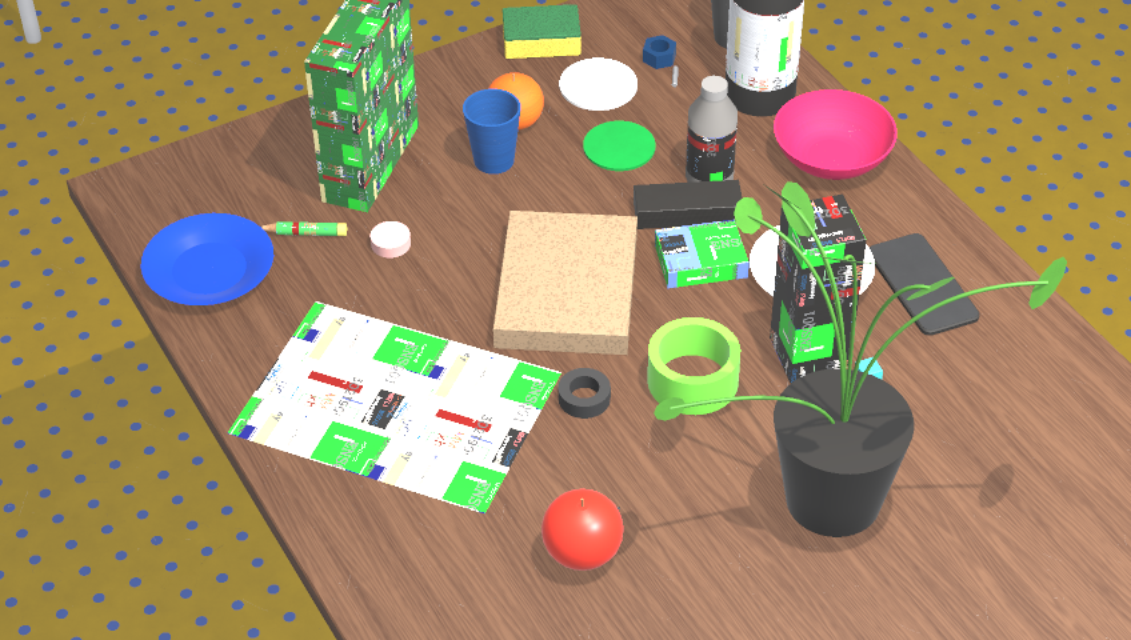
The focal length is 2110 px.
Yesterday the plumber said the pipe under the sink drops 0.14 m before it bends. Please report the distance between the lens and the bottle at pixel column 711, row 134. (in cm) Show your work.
Physical size ≈ 5.5 cm
Opposite edges: (687, 128), (735, 130)
Size in the image = √((735 - 687)² + (130 - 128)²) = 48 px
Depth = focal length · physical size / size in the image = 2110 · 5.5 / 48 = 241.8 cm
